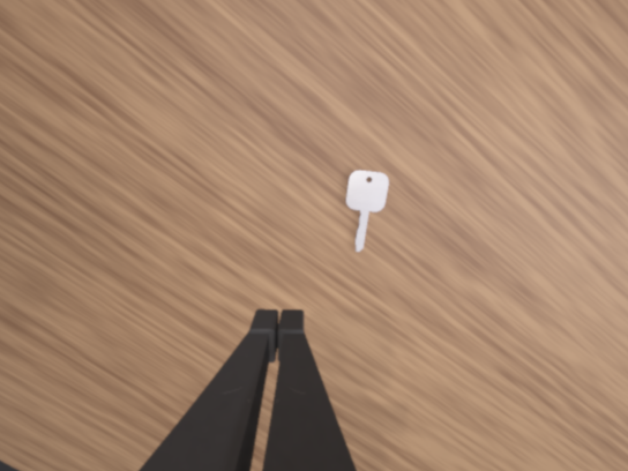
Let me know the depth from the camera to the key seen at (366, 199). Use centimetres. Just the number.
19.5

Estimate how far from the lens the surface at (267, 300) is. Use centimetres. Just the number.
22.2

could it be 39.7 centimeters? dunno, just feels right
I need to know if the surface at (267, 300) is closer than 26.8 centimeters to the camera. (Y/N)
Y

